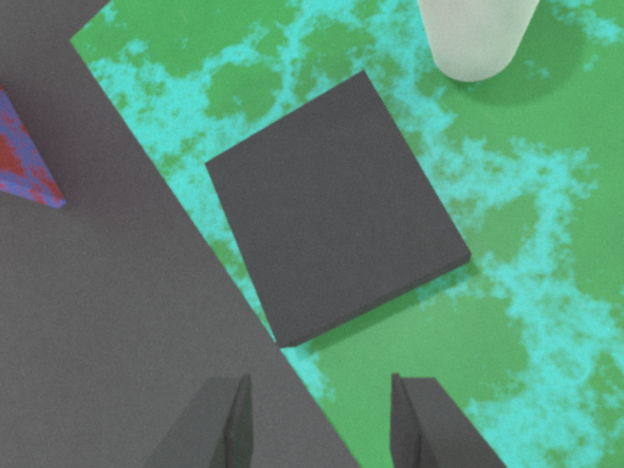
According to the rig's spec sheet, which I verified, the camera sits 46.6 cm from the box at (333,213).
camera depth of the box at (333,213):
46.6 cm.
